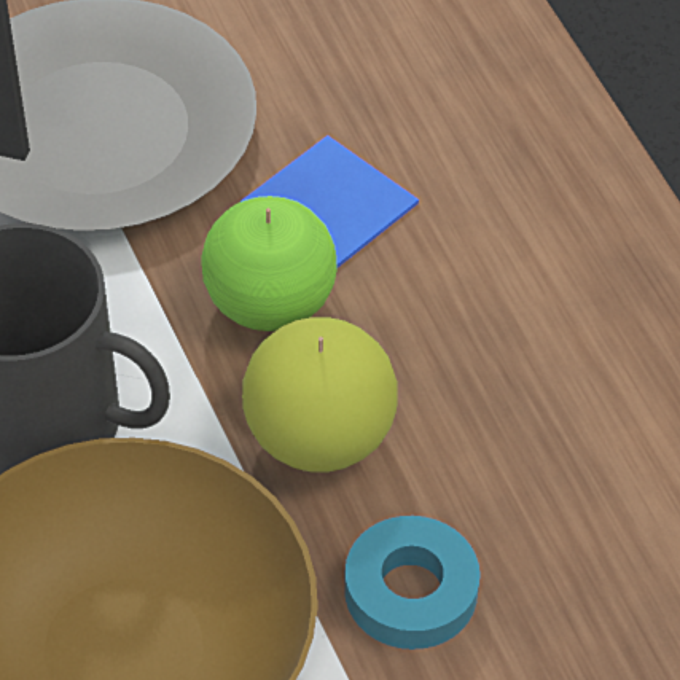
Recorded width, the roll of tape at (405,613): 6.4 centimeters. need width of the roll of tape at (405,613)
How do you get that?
True size = 6.4 cm (as stated)
There's nothing to calculate: the width is 6.4 cm.
